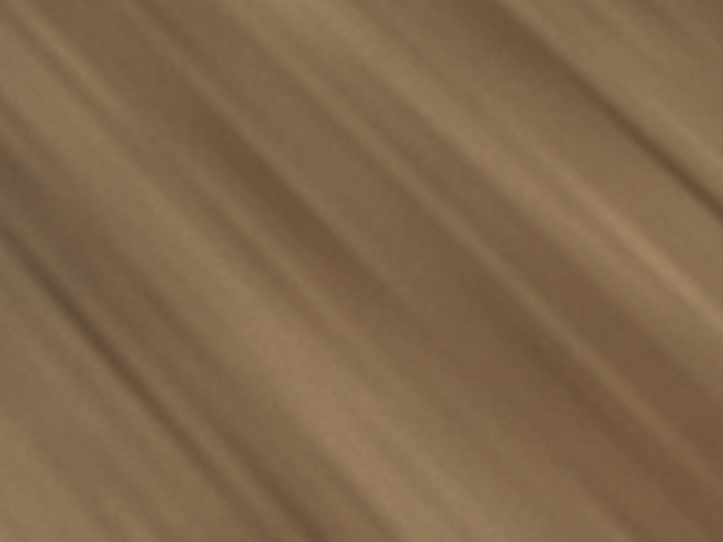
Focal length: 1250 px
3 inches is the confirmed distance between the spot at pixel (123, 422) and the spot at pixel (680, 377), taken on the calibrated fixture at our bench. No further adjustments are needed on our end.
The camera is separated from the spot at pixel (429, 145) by 7 inches.
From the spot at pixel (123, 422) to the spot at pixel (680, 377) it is 3 inches.
